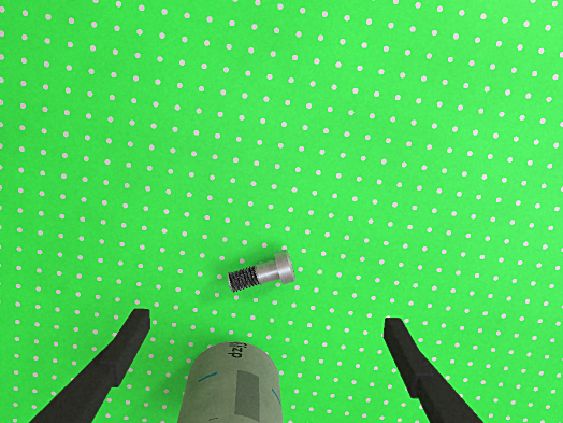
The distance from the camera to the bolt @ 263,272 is 33.3 cm.
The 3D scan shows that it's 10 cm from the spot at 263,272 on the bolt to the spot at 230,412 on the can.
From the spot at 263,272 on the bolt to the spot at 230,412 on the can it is 10 cm.
